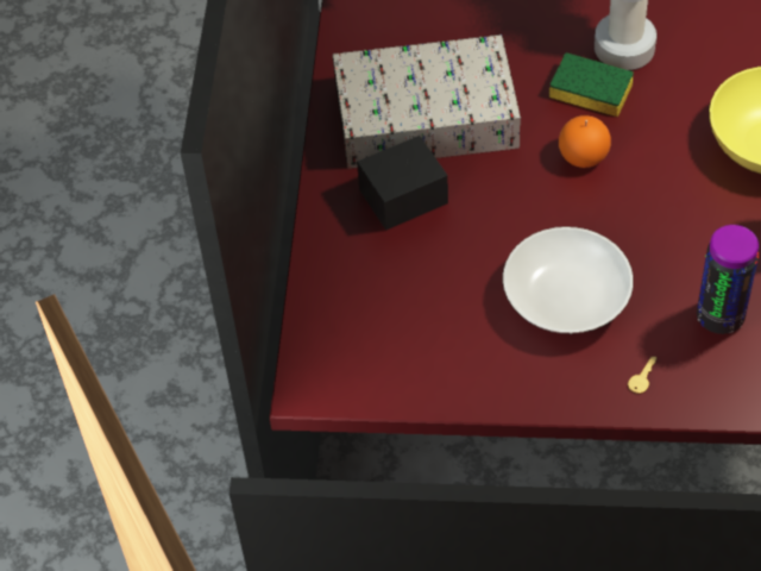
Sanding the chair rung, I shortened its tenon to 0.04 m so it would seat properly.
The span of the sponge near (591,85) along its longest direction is 0.1 m.
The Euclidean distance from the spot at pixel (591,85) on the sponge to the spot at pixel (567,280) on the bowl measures 0.31 m.
